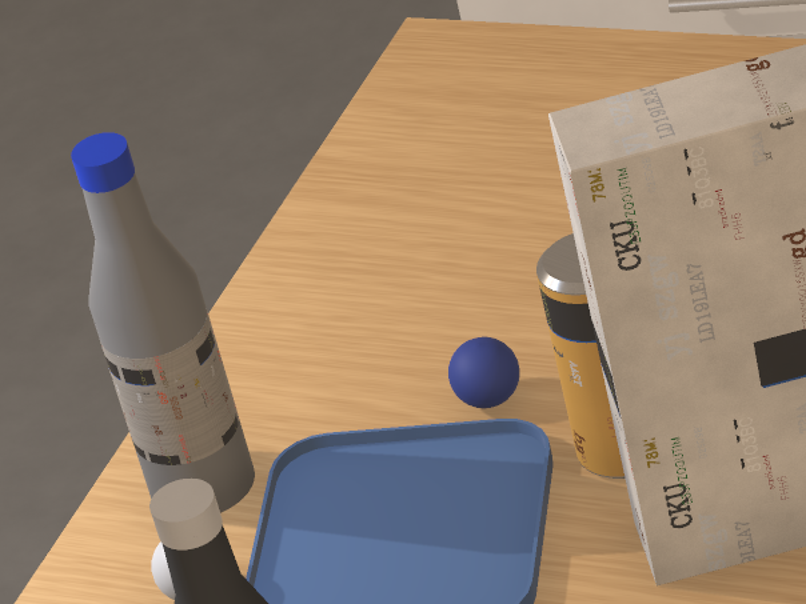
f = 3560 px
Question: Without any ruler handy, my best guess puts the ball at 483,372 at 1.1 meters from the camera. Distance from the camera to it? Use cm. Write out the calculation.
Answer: Actual span ≈ 3.9 cm
Edge pixels: (449, 372), (519, 372)
Apparent span = 519 - 449 = 70 px
Depth = focal length * actual span / apparent span = 3560 * 3.9 / 70 = 198.3 cm
